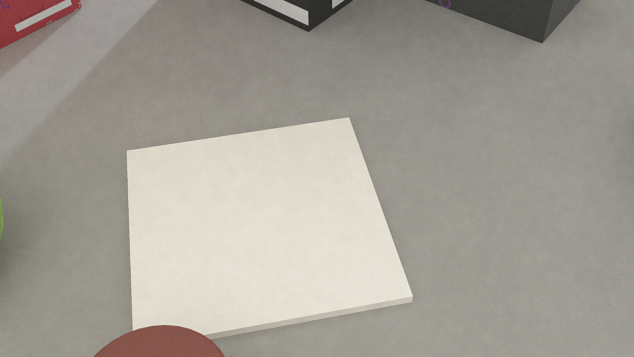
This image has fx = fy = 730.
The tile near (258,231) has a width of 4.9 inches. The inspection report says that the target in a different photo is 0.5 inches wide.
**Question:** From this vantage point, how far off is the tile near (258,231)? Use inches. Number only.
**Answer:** 14

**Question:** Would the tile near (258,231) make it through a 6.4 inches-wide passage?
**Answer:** Yes.

